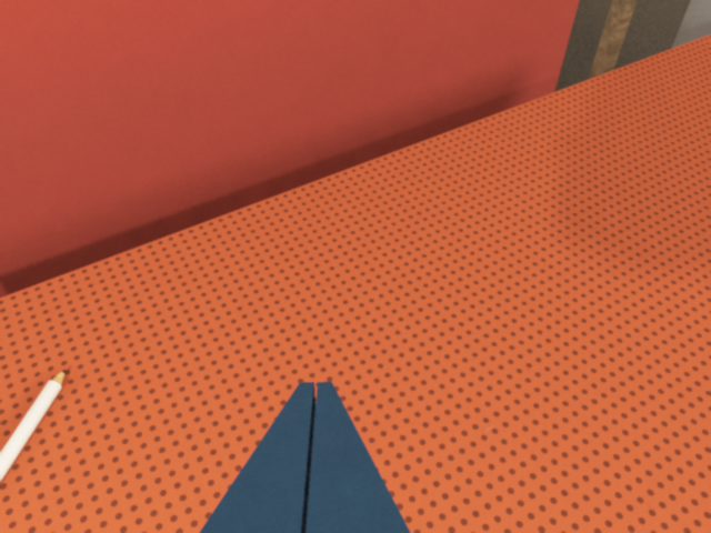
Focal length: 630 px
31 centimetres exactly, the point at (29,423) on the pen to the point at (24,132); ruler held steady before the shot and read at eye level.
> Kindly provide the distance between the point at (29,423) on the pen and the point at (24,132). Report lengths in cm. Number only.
31
